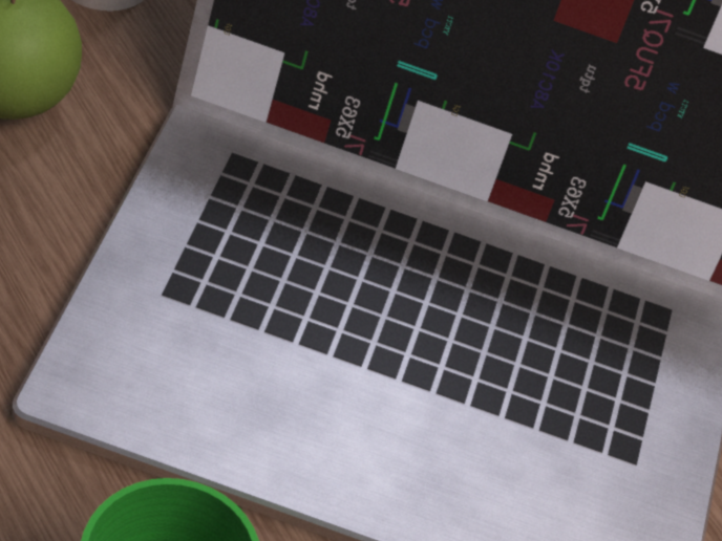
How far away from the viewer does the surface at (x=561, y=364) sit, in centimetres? 92.9
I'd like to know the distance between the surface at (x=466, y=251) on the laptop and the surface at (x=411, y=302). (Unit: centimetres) 5.2
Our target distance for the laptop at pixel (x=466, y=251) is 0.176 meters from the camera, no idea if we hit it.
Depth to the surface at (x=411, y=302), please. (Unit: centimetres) 93.6
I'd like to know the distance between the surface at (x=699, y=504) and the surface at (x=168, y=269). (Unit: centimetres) 30.3
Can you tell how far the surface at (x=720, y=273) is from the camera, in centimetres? 97.3
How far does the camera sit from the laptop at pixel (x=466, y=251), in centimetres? 96.7
